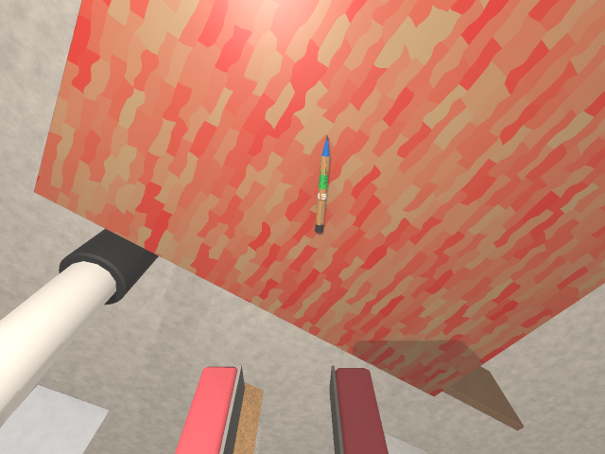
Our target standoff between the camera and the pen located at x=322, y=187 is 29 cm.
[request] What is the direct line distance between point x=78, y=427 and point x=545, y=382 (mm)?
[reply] 3140
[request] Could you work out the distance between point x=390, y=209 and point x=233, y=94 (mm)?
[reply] 224
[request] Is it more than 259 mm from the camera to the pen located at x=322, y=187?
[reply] Yes.
